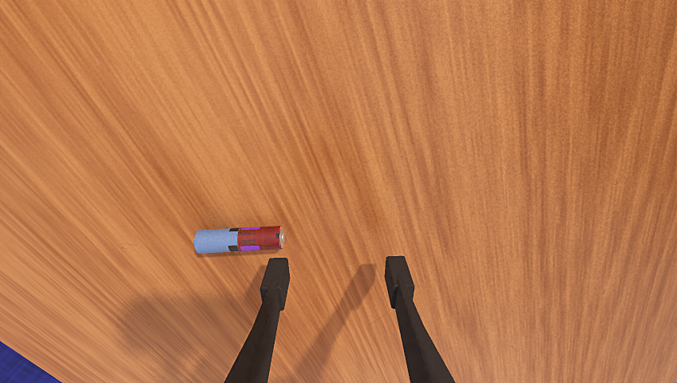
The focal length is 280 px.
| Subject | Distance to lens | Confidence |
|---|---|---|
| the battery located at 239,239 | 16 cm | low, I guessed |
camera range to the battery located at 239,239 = 16.5 cm.
